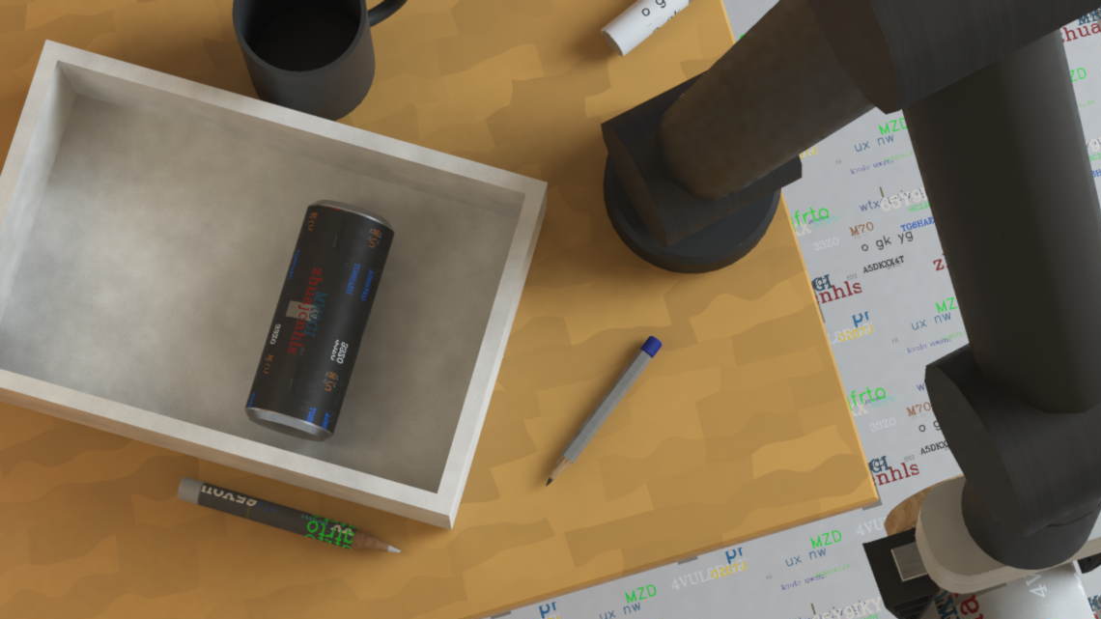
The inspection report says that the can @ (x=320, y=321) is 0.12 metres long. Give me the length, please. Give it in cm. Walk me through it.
Actual size = 12.0 cm (your figure)
There's nothing to calculate: the length is 12.0 cm.
